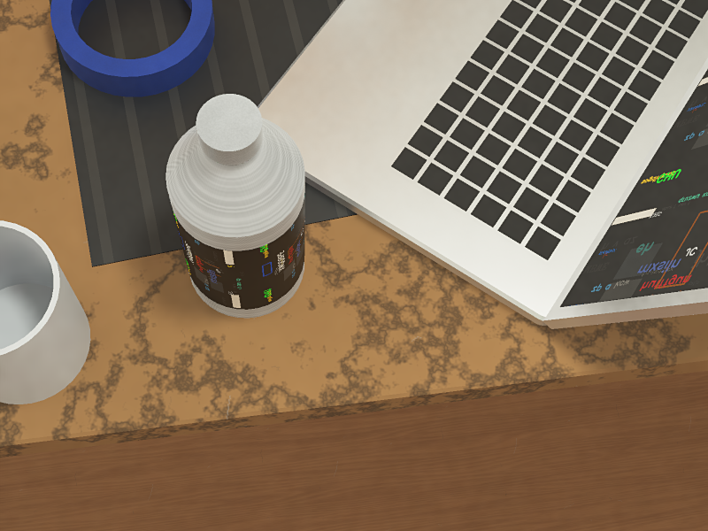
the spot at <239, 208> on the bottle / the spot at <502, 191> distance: 8 in
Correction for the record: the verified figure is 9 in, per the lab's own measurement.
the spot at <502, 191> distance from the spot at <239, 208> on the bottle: 9 in
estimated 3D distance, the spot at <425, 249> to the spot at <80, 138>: 10 in
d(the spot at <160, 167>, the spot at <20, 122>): 4 in
